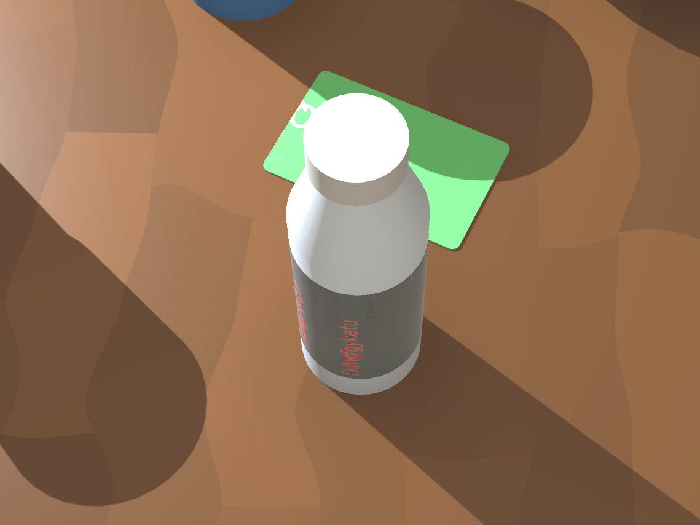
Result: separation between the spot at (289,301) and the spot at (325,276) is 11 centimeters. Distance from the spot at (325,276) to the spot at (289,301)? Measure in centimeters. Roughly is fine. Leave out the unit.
11
